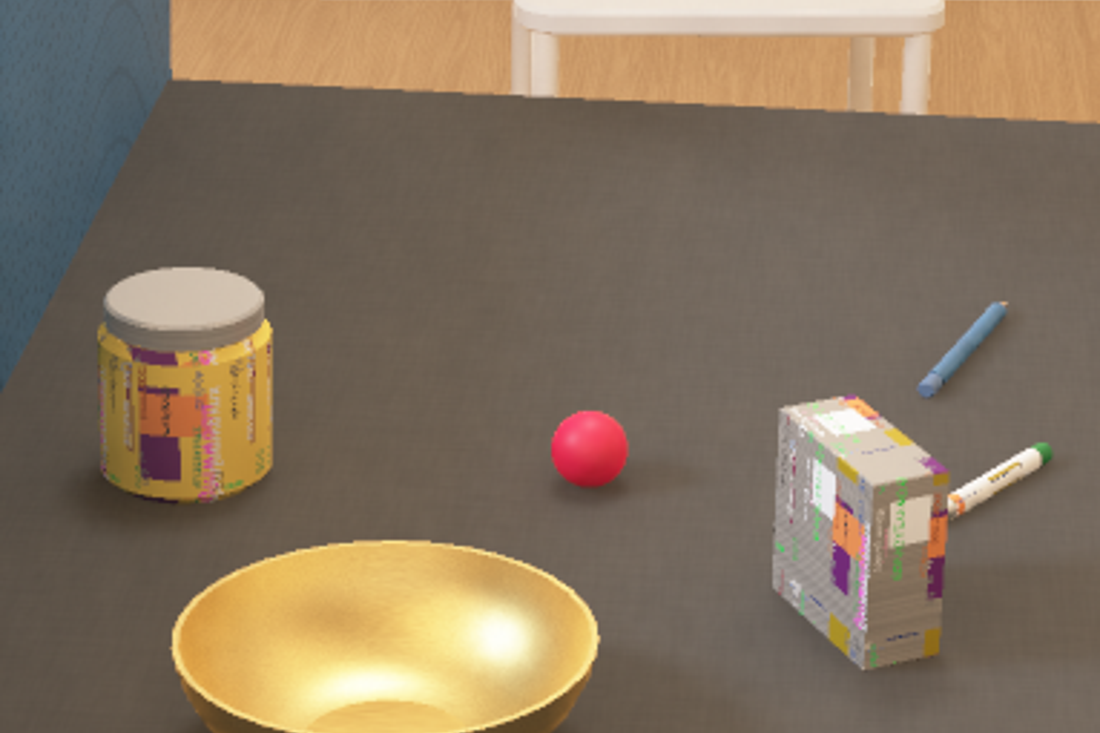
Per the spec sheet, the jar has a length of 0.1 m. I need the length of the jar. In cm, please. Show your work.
Actual size ≈ 10.0 cm (as stated)
So the length is 10.0 cm.
